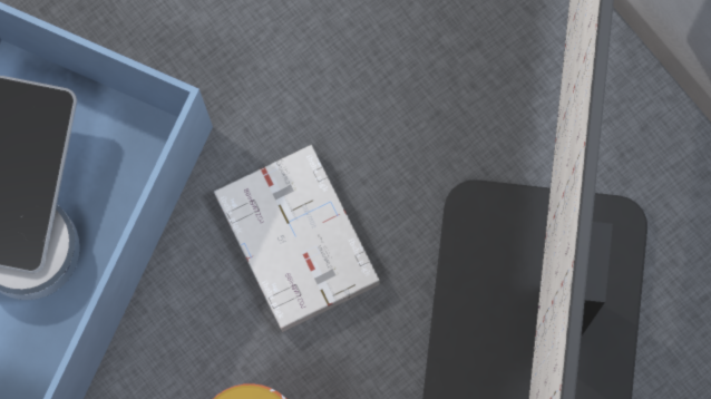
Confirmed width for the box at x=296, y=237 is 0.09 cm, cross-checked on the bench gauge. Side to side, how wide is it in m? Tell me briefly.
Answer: About 0.09 m, going by the photo. Is 0.09 cm a typo?
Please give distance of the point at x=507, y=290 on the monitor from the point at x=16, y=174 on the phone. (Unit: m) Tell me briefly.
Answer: I get 0.41 m.
